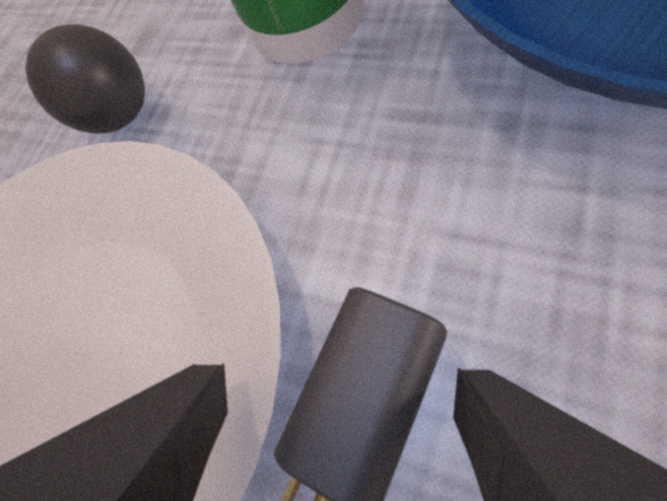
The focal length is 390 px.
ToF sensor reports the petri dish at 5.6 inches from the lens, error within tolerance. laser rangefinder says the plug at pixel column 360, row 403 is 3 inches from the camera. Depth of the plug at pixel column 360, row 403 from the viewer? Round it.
3 inches from the camera.
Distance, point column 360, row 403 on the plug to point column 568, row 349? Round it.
It comes to 2 inches.
